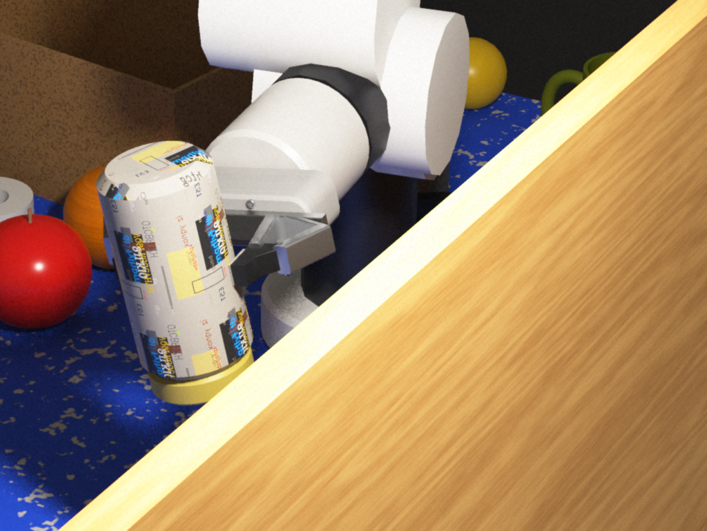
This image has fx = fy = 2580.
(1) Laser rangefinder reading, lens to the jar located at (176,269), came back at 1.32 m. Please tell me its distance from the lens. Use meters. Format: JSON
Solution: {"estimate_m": 1.32}
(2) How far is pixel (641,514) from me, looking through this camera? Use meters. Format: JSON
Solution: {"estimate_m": 1.39}
